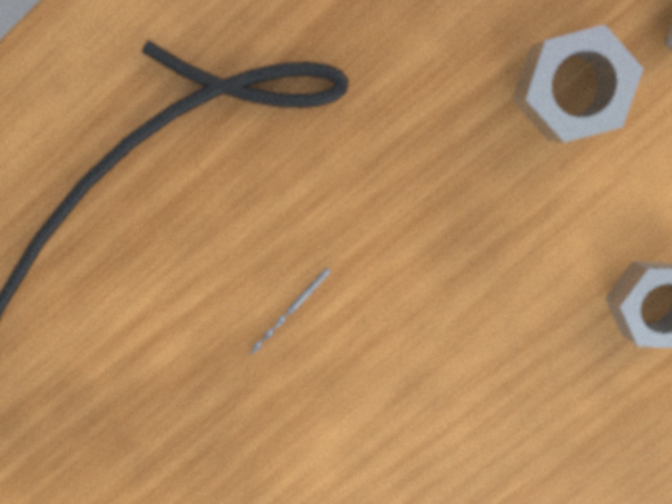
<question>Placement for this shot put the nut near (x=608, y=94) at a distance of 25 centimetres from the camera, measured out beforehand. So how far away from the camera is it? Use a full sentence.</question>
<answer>Measured from the camera, the nut near (x=608, y=94) is 25 centimetres away.</answer>
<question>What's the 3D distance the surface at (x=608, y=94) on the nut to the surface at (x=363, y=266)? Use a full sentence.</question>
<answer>Going straight from the surface at (x=608, y=94) on the nut to the surface at (x=363, y=266) covers 9.1 centimetres.</answer>
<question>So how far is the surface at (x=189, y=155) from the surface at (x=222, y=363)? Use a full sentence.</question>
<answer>A straight line from the surface at (x=189, y=155) to the surface at (x=222, y=363) would be 7 centimetres long.</answer>
